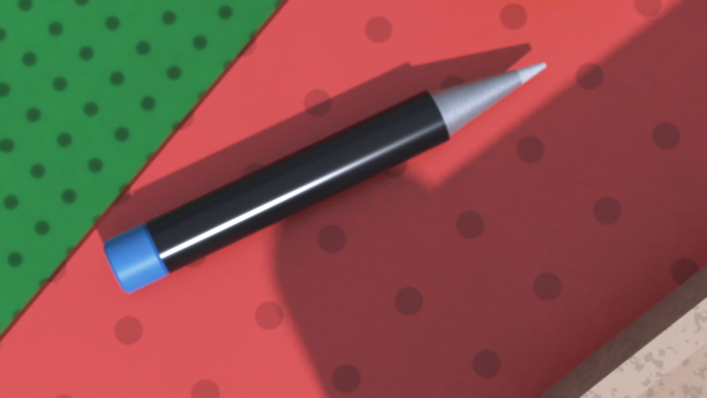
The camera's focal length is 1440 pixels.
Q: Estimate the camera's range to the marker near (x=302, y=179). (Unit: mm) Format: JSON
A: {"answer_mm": 421}
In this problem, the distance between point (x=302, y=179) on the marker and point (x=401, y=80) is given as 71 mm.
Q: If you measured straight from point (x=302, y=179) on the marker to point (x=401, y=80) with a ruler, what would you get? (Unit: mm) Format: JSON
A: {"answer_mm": 71}
